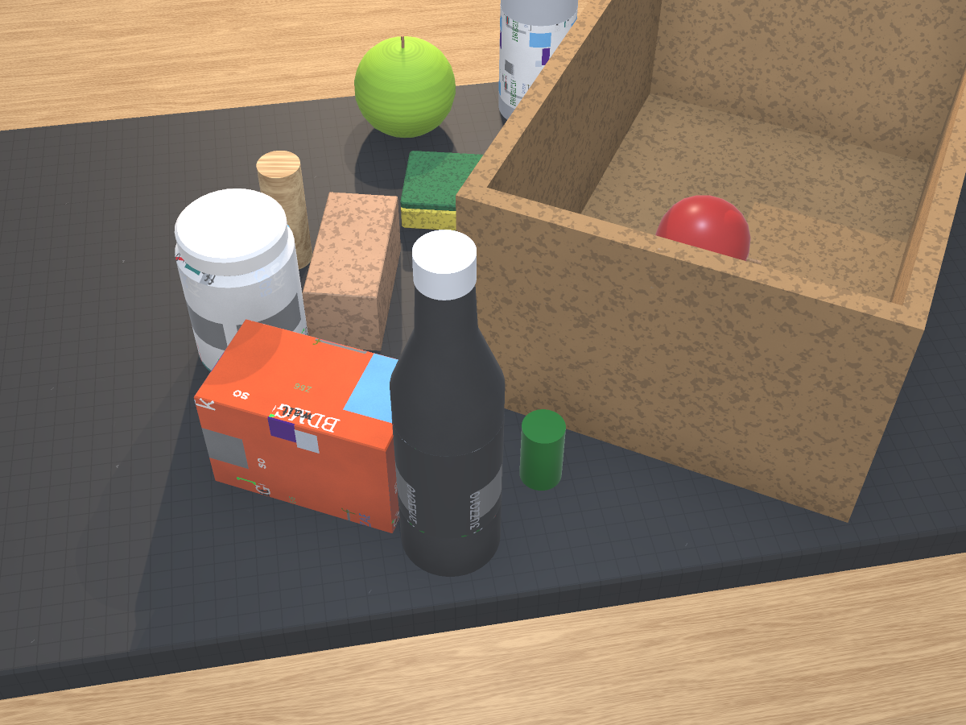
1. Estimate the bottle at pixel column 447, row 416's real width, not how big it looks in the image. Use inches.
About 2.3 inches
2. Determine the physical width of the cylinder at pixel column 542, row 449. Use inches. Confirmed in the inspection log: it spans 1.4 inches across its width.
1.4 inches
